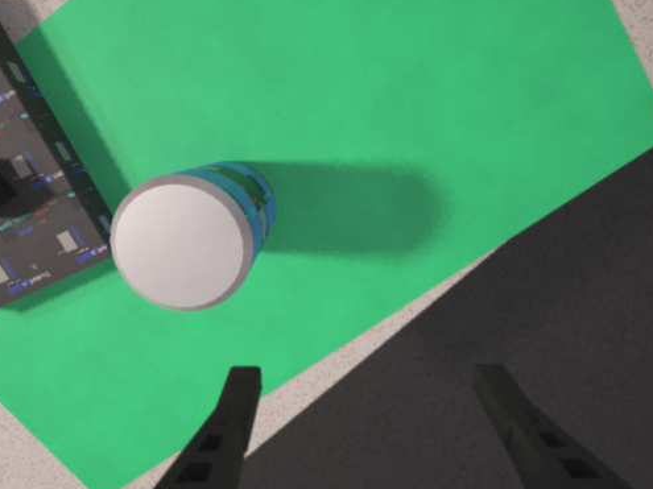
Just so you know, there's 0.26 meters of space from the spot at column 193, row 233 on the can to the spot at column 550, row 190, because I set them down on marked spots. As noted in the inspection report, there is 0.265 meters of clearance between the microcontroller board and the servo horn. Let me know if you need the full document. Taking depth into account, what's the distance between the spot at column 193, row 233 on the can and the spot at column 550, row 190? 0.26 meters.
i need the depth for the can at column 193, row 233 0.2 meters.
